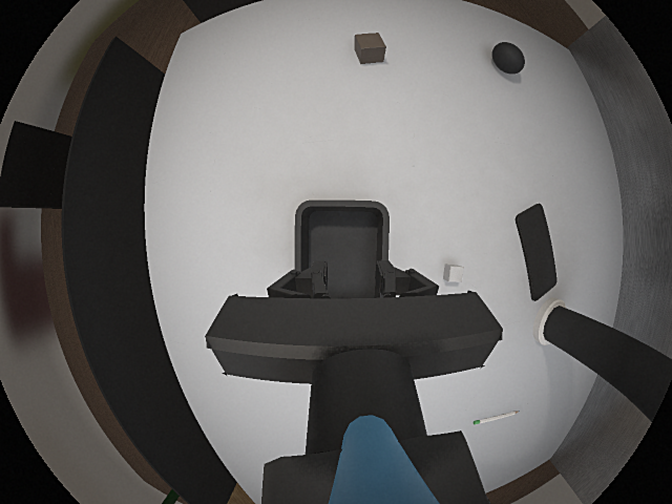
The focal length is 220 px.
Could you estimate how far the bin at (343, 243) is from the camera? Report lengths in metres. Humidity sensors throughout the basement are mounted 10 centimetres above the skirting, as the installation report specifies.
~0.283 m
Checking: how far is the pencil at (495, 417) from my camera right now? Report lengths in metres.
~0.288 m
